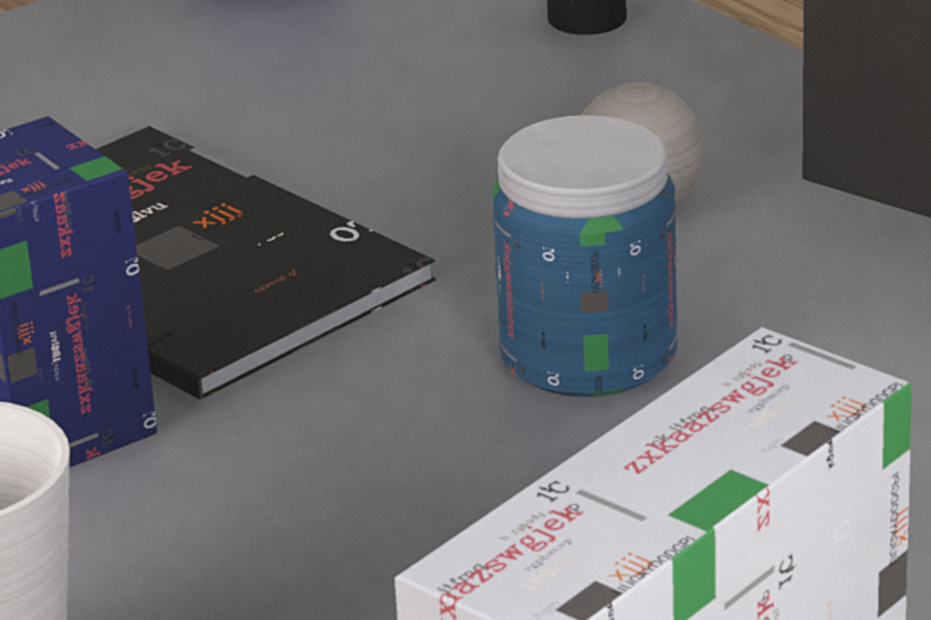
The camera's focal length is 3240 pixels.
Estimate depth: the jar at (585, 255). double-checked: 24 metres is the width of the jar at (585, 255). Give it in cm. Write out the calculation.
24 metres can't be right, so I'll go by the picture.
Physical span ≈ 8.1 cm
Endpoints: (495, 257), (675, 254)
Span in pixels = √((675 - 495)² + (257 - 254)²) = 180 px
Depth = focal length · physical span / span in pixels = 3240 · 8.1 / 180 = 145.8 cm
